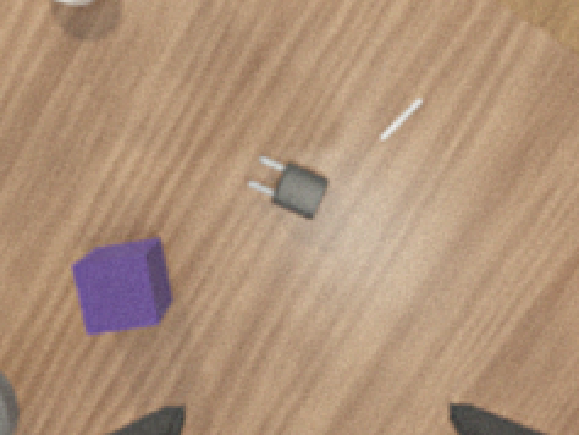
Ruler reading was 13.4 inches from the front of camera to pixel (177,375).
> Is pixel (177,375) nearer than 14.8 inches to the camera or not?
yep
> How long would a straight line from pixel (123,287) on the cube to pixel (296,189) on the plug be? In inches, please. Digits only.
4.1
